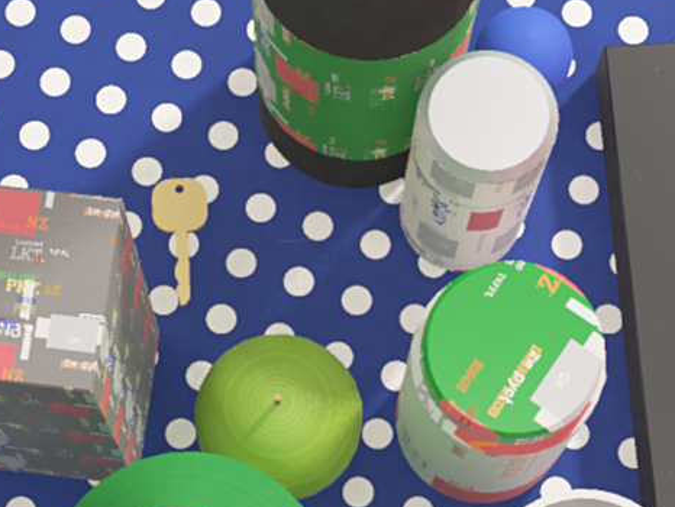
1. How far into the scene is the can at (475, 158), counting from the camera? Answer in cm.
74.4
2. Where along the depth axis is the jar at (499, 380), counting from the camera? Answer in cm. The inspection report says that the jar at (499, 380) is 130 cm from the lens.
130
